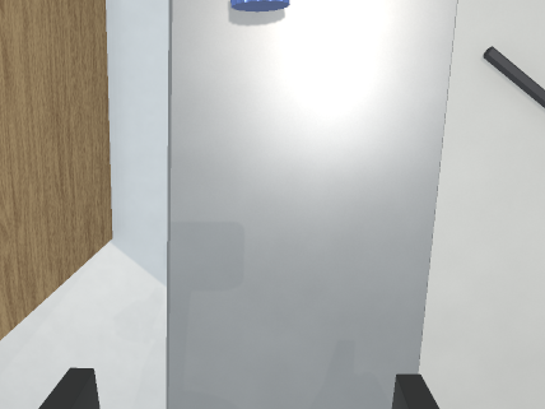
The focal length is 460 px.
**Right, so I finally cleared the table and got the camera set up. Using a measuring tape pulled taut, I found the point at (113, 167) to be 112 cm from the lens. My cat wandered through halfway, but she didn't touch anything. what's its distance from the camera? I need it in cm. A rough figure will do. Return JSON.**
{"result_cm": 112}

